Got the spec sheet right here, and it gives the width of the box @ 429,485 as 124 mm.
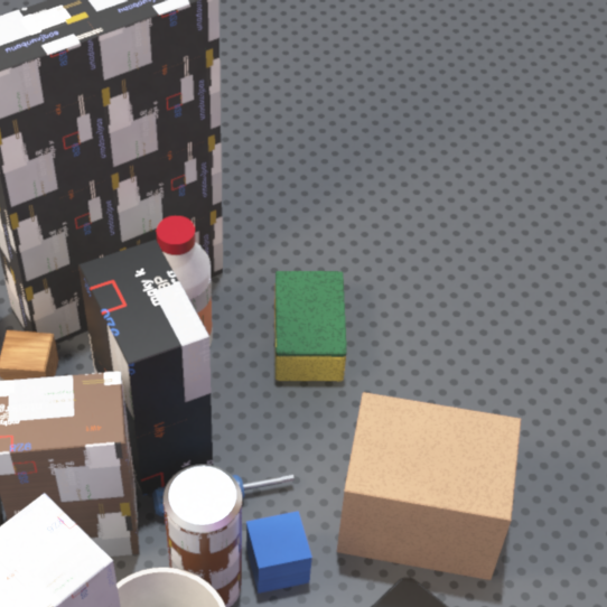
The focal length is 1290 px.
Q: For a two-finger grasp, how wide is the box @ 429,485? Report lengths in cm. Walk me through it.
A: Physical size ≈ 12.4 cm, as given
So the width is 12.4 cm.
